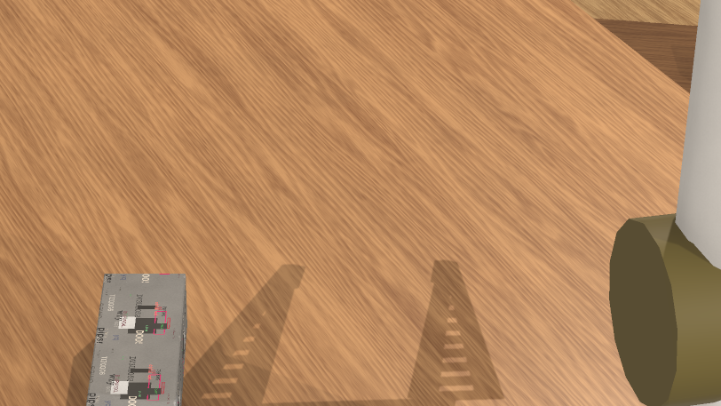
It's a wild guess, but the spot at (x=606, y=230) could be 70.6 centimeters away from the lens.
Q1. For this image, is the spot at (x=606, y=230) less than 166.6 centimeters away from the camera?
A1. yep

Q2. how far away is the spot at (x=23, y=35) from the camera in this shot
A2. 147.4 centimeters

